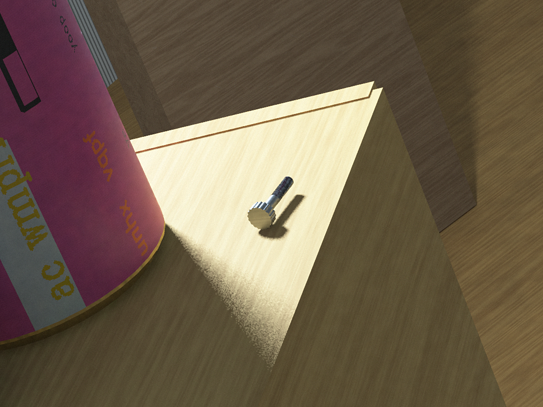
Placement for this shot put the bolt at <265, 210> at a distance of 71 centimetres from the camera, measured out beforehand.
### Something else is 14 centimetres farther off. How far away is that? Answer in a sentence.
That would be 85 centimetres.

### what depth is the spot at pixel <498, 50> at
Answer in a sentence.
The camera is 508.8 centimetres from the spot at pixel <498, 50>.

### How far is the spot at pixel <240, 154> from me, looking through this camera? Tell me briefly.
77.5 centimetres.

